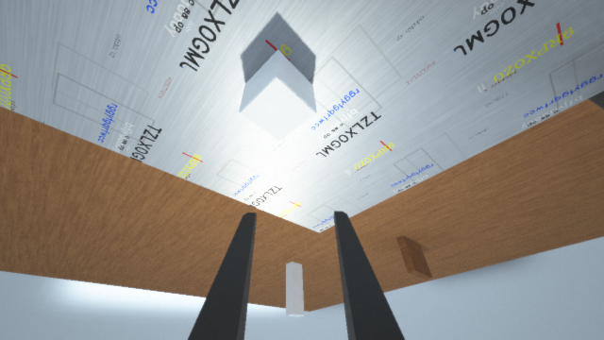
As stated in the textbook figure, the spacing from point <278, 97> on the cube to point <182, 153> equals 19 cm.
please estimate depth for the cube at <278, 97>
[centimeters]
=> 20.5 cm
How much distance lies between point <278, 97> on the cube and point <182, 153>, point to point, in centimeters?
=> 19 cm
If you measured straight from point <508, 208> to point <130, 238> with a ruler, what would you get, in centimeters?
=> 442.3 cm
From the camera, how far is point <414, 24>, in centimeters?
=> 21.3 cm
